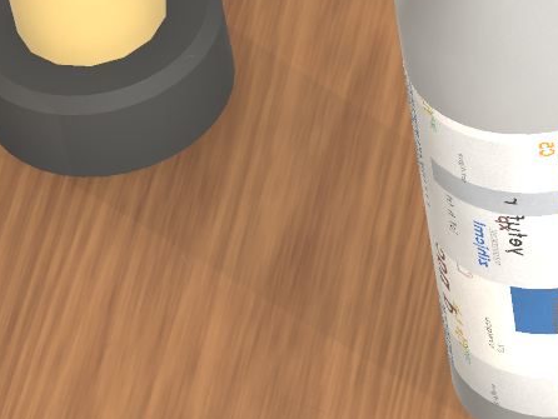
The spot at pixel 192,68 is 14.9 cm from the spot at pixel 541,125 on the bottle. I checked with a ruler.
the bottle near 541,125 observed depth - 72.4 cm.
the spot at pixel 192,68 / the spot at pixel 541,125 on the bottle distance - 14.9 cm.
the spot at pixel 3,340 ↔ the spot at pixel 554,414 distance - 12.9 cm.
